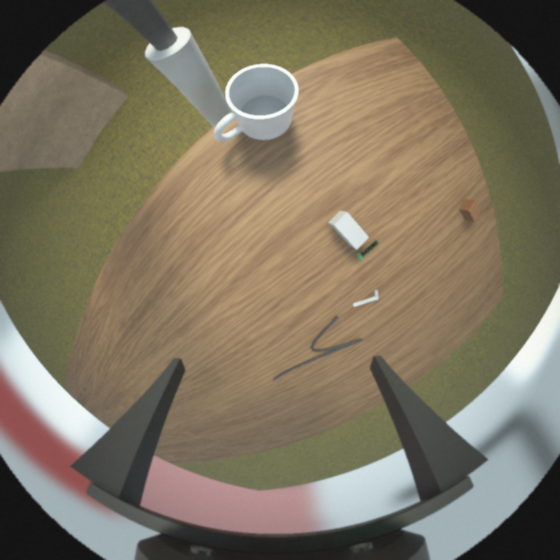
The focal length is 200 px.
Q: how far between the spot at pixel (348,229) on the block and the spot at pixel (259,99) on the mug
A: About 23.8 centimeters
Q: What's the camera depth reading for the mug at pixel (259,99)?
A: About 21.8 centimeters
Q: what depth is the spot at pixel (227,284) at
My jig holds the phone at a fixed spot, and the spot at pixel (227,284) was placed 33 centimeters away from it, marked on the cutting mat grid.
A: 33 centimeters
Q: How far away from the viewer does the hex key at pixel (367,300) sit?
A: About 34.4 centimeters
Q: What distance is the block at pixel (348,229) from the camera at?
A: About 27 centimeters
